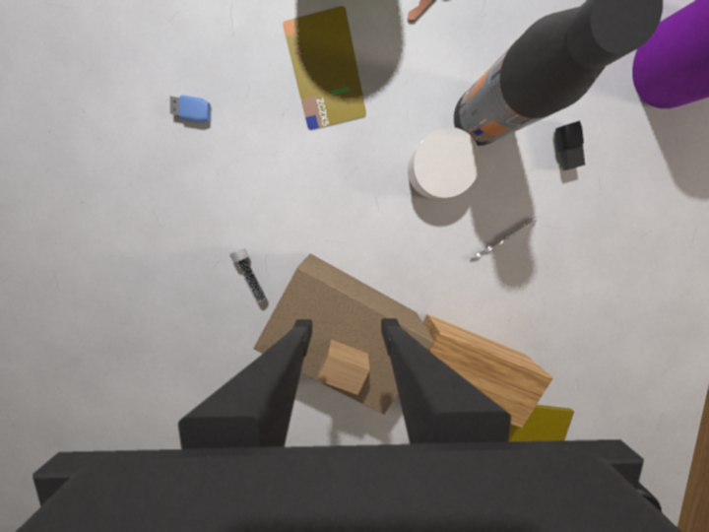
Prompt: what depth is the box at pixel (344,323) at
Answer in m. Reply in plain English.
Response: The distance between the lens and the box at pixel (344,323) is 0.218 m.

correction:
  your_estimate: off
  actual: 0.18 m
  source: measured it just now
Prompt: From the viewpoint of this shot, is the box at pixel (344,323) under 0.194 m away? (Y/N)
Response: Y

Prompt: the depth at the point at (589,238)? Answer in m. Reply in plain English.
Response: The point at (589,238) has a depth from the camera of 0.223 m.

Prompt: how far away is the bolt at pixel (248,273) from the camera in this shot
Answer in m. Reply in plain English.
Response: Measured from the camera, the bolt at pixel (248,273) is 0.219 m away.

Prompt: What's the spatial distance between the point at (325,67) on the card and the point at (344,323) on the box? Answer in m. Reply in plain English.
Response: Straight-line distance, the point at (325,67) on the card to the point at (344,323) on the box: 0.179 m.

